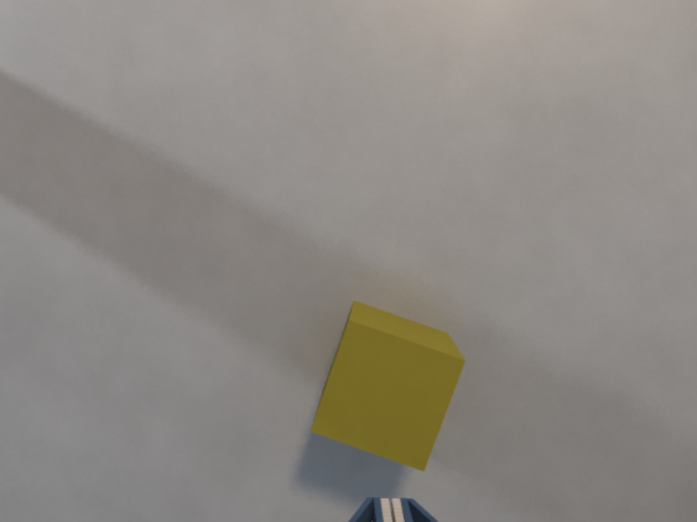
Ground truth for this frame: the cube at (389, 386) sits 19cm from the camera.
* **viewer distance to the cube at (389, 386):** 19cm.
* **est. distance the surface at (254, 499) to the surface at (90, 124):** 19cm.
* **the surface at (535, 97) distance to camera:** 22cm.
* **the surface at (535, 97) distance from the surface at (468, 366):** 12cm.
